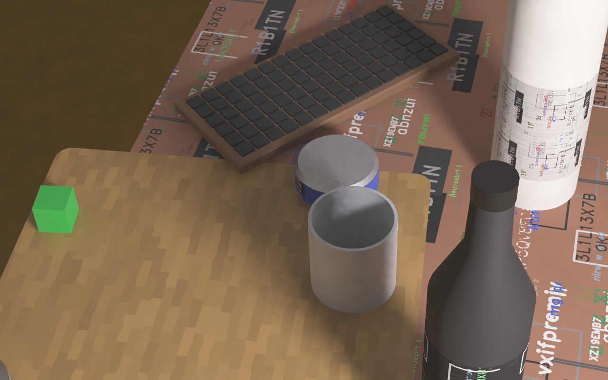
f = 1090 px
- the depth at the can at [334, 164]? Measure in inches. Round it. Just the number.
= 43
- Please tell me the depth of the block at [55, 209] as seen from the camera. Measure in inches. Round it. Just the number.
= 42
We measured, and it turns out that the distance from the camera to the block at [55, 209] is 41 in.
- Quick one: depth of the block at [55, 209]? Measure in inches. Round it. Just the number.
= 41
